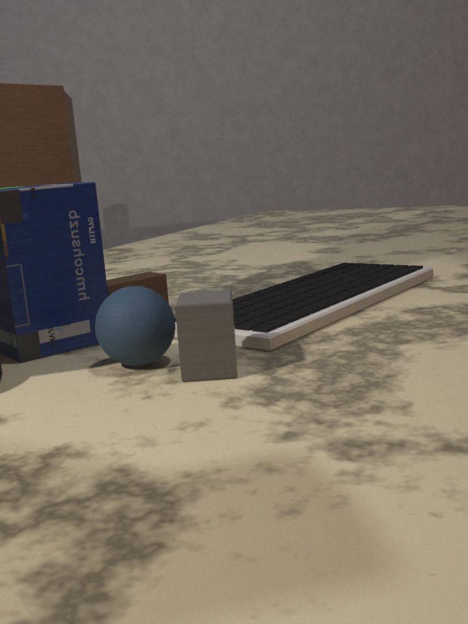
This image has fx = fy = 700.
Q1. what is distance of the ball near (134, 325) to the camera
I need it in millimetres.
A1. 556 millimetres

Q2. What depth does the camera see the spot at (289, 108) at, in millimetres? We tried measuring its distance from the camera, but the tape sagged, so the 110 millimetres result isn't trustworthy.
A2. 4074 millimetres

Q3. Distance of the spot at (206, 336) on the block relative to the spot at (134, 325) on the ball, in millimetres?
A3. 64 millimetres

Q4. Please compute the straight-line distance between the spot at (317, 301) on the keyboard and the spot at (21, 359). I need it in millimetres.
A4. 293 millimetres

